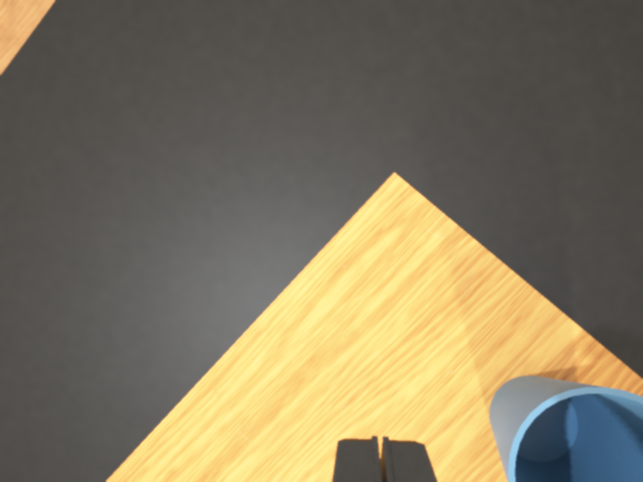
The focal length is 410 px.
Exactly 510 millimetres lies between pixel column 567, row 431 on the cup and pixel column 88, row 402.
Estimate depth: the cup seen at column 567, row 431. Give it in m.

0.375 m.

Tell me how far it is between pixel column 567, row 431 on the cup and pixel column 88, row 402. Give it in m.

0.51 m.

